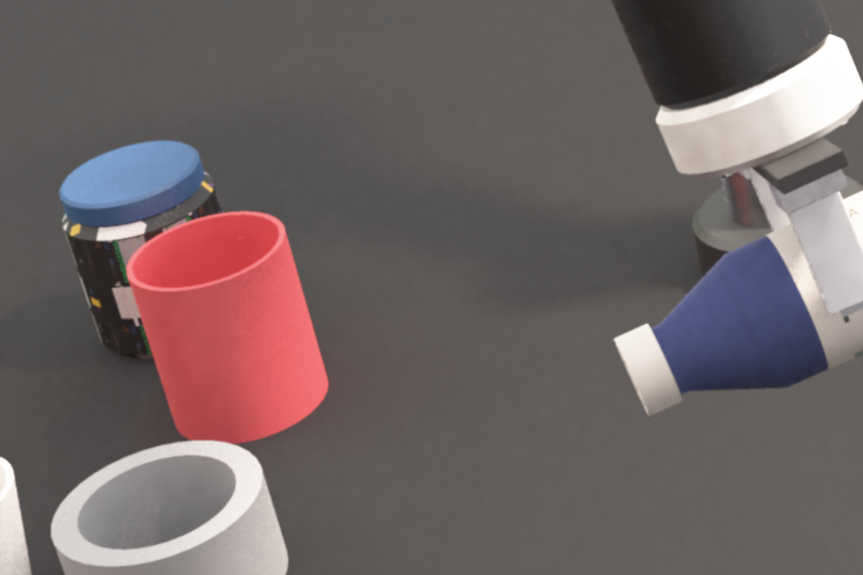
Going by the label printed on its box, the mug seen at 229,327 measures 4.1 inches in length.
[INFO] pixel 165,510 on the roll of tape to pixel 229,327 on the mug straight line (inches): 3.4
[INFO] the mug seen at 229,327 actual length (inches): 4.1
